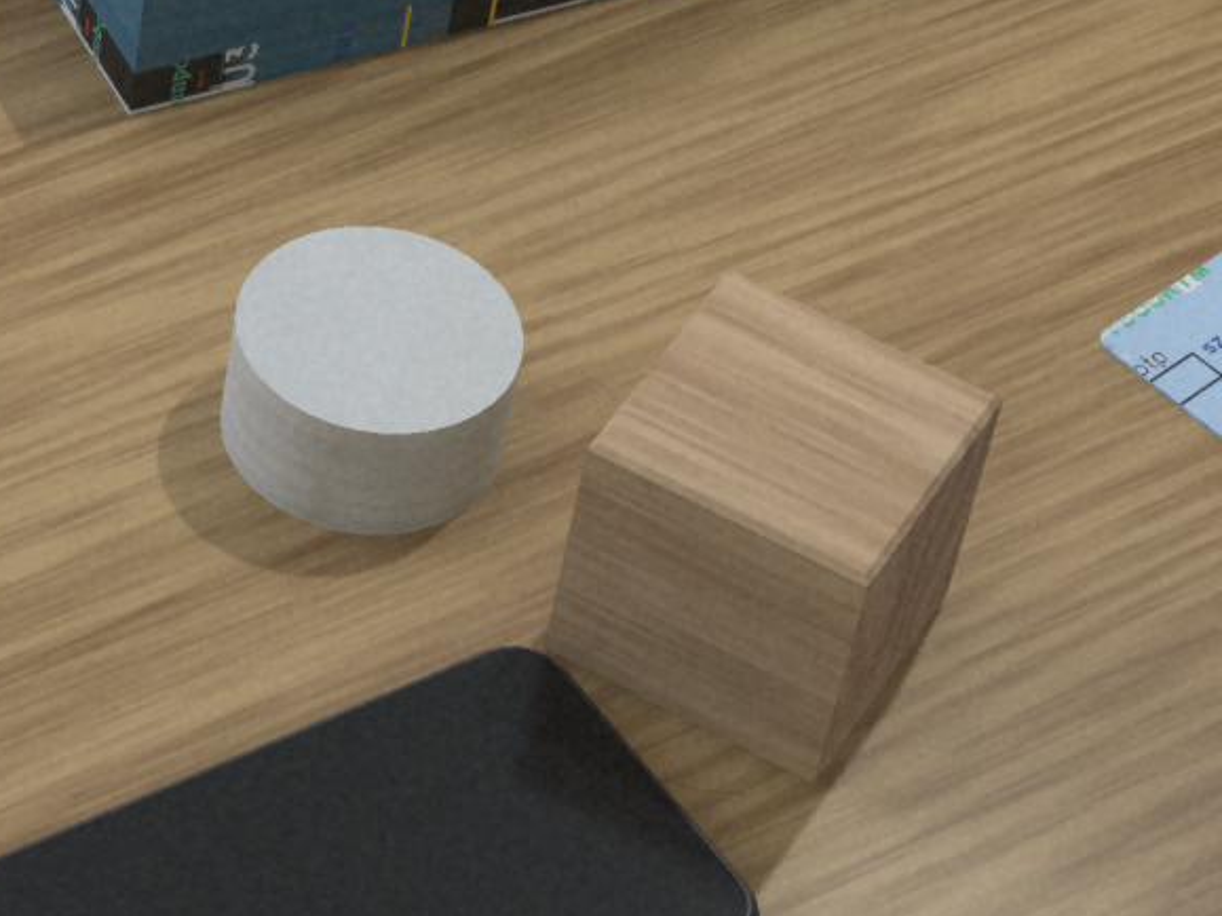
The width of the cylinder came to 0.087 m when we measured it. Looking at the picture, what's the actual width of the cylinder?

0.087 m

